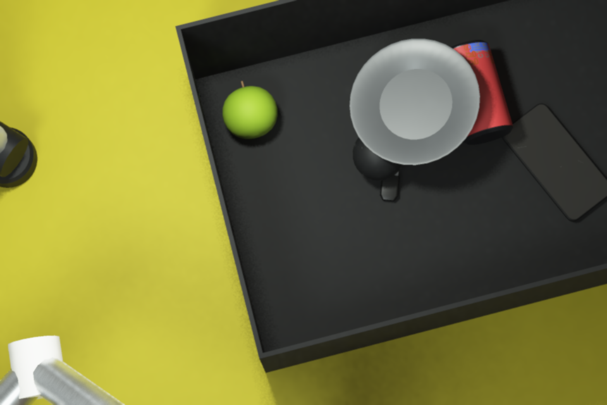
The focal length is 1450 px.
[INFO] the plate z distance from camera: 1.83 m
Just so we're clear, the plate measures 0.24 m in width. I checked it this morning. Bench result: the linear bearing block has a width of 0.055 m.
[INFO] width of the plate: 0.24 m
